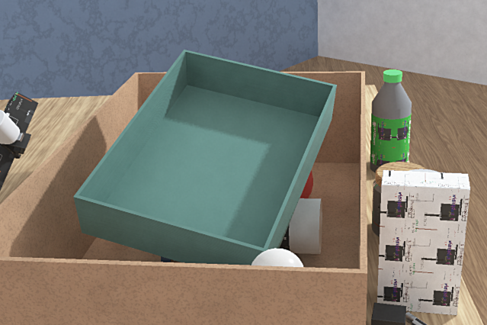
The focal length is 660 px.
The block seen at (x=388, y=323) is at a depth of 73.7 cm.
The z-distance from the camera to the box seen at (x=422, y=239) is 75.3 cm.
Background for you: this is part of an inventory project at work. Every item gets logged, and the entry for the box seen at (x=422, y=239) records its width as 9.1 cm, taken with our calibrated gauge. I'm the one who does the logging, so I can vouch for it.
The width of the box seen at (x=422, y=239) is 9.1 cm.
